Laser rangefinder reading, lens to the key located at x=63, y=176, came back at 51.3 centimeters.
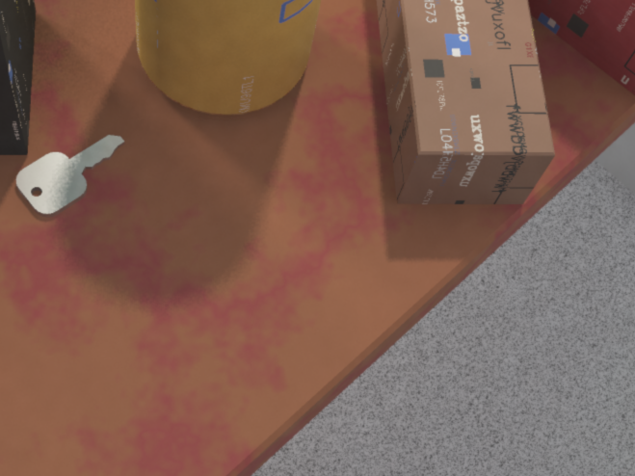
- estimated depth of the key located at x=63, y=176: 51.3 centimeters
